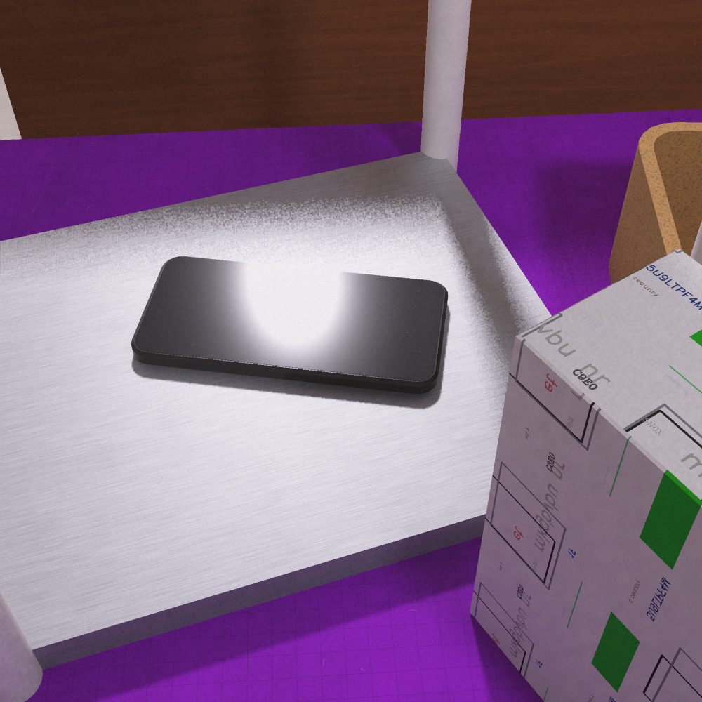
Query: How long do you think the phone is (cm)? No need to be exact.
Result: 14
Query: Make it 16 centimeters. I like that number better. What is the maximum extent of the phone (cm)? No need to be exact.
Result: 14
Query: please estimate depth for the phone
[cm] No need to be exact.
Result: 46
